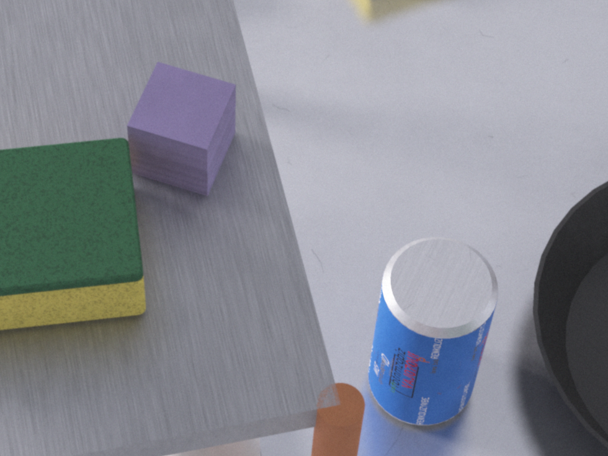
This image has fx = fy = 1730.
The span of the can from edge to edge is 0.064 m.
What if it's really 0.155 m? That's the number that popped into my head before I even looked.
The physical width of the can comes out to 0.064 m.
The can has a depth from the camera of 0.966 m.
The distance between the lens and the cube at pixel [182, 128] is 0.732 m.
